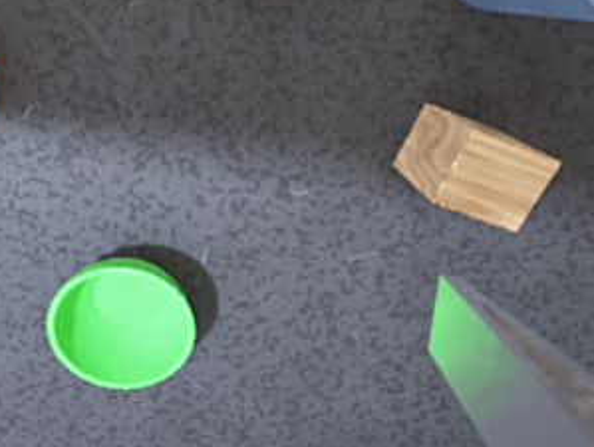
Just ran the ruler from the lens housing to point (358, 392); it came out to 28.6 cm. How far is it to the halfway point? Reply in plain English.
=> That would be 14.3 cm.
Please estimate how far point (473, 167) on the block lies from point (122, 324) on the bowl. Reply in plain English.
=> Straight line: 17.1 cm.
